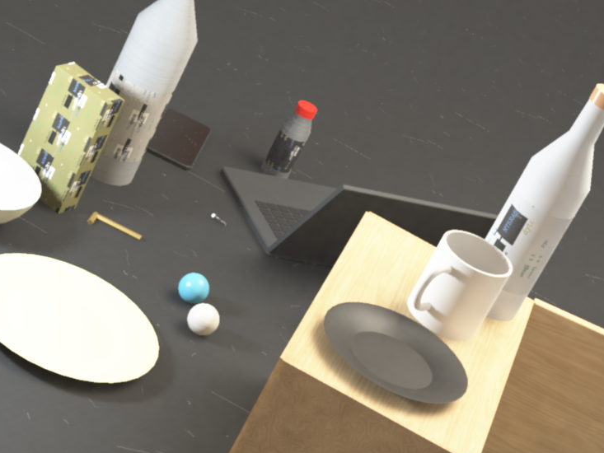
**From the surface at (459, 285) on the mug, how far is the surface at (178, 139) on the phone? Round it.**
87 cm

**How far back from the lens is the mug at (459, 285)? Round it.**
234 cm

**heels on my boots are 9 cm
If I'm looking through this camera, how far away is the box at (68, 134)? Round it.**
275 cm

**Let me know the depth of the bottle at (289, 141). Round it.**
313 cm

